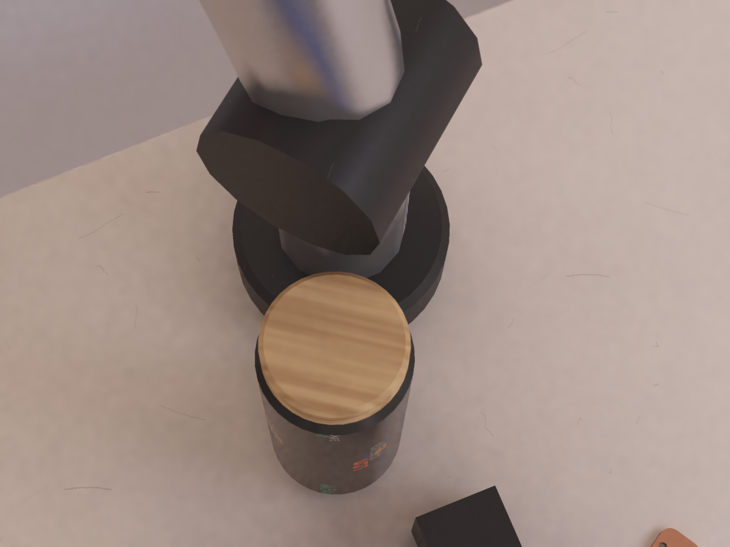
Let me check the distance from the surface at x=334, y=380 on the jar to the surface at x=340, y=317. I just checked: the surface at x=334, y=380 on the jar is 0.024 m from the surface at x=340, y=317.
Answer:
0.024 m
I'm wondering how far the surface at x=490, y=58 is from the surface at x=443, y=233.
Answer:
0.122 m
